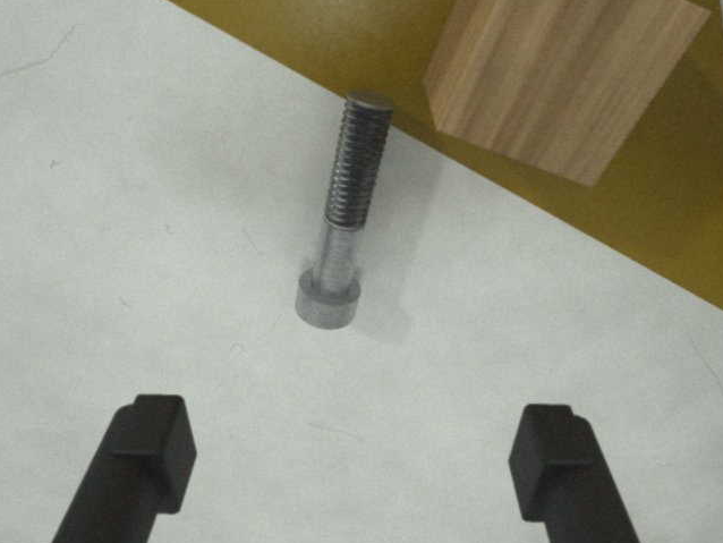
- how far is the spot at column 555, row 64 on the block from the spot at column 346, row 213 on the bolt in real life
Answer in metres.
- 0.082m
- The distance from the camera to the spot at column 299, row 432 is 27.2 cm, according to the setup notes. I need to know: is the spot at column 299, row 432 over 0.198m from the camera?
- yes
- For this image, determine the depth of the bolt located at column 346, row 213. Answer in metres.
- 0.177m
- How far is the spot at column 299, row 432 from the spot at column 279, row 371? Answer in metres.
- 0.044m
